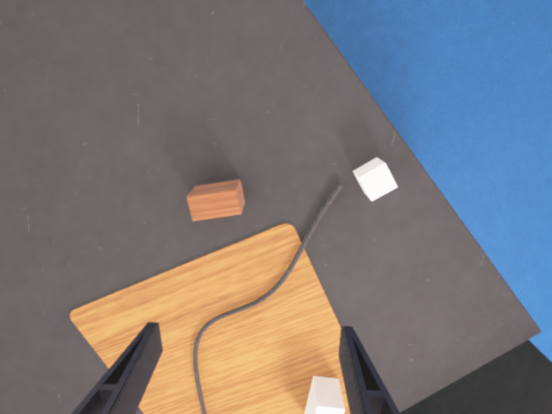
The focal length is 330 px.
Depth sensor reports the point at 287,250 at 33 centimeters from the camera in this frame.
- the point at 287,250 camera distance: 33 centimeters.
